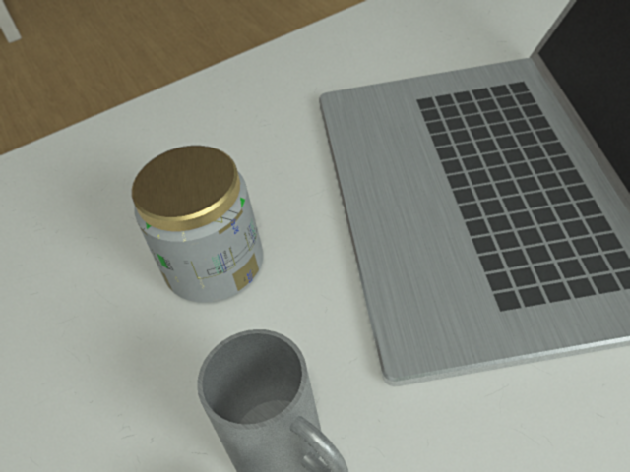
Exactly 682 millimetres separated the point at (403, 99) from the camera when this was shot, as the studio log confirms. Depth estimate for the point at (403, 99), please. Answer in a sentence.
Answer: The distance between the lens and the point at (403, 99) is 682 millimetres.
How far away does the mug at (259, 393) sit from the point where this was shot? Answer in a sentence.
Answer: Measured from the camera, the mug at (259, 393) is 469 millimetres away.
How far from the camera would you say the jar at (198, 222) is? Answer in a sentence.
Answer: In camera coordinates, the jar at (198, 222) has a depth of 478 millimetres.
